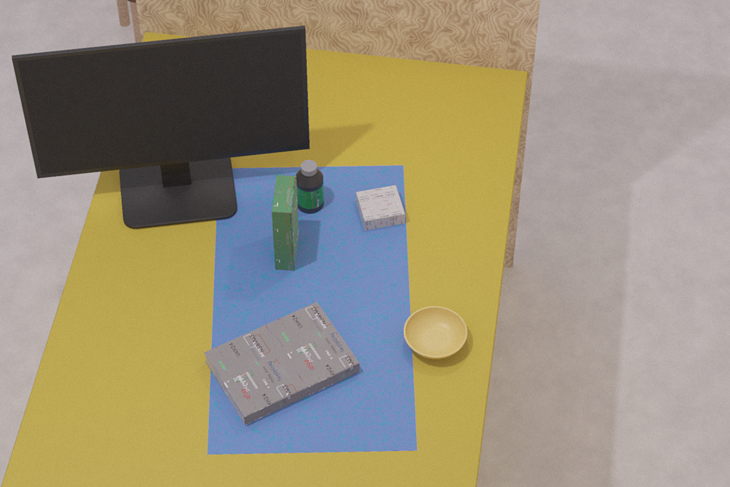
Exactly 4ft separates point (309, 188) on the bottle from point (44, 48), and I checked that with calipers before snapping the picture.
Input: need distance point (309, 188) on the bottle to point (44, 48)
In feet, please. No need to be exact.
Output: That's given as 4ft.
